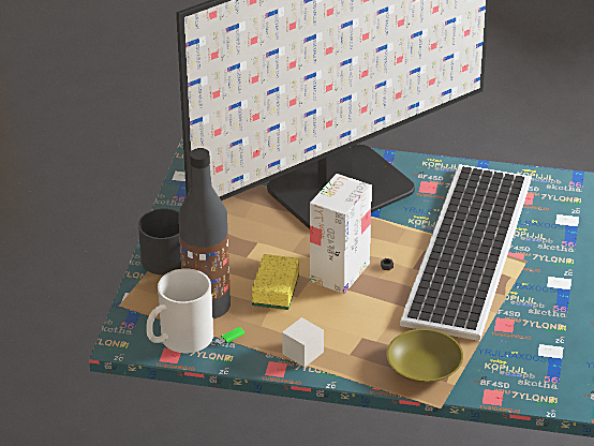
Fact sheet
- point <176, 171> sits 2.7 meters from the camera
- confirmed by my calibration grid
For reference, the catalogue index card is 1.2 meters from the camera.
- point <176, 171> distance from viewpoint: 2.7 meters
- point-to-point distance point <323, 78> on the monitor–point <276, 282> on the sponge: 0.29 meters
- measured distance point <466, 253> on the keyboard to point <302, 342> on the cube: 0.31 meters
